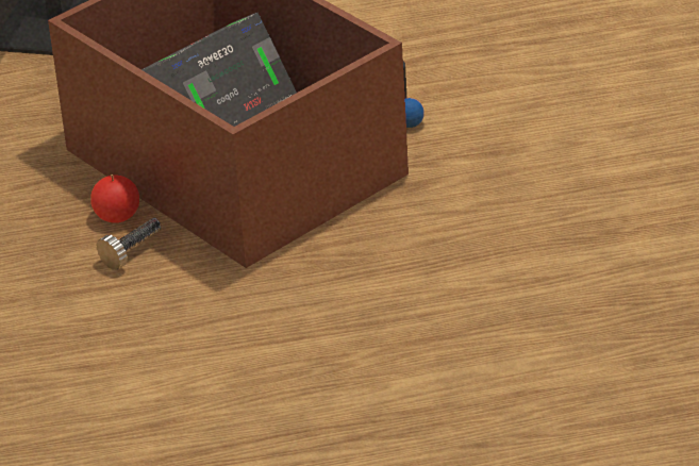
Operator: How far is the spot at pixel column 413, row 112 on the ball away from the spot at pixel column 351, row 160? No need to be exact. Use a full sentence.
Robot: The 3D distance between the spot at pixel column 413, row 112 on the ball and the spot at pixel column 351, row 160 comes to 20 centimeters.
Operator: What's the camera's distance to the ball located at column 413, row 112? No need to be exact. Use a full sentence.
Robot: The camera is separated from the ball located at column 413, row 112 by 383 centimeters.
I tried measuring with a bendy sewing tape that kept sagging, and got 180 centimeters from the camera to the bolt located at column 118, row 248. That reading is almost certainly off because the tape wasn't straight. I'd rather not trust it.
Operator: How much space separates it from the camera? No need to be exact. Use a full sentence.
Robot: The scene depth at the bolt located at column 118, row 248 is 360 centimeters.
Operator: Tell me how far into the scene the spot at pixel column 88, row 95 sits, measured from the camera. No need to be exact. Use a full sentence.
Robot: Measured from the camera, the spot at pixel column 88, row 95 is 374 centimeters away.
